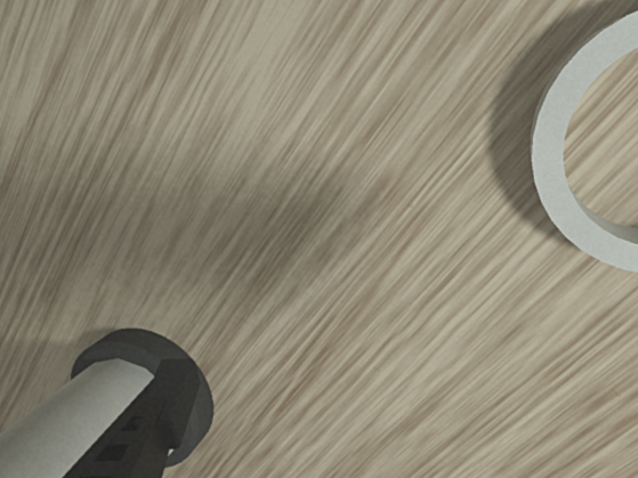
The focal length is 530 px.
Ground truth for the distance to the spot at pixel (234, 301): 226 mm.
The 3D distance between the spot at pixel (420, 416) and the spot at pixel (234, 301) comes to 91 mm.
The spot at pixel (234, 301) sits 226 mm from the camera.
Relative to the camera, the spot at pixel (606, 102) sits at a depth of 156 mm.
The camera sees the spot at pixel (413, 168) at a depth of 182 mm.
